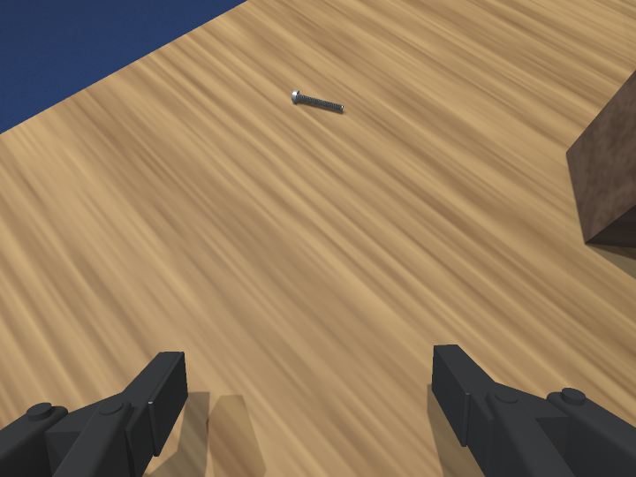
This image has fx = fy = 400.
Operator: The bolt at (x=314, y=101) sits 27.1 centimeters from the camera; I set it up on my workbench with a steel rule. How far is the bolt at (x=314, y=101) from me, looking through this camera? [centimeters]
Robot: 27.1 centimeters.
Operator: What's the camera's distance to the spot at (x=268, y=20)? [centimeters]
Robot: ~31.9 centimeters.
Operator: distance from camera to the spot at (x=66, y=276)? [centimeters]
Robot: ~21.8 centimeters.
